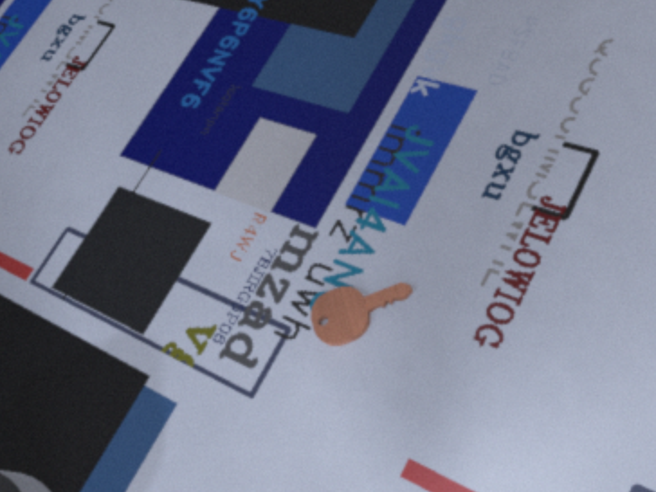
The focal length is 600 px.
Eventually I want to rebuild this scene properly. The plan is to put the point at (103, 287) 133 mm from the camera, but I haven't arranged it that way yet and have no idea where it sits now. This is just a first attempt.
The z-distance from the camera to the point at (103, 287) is 279 mm.
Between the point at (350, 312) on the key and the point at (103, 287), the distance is 119 mm.
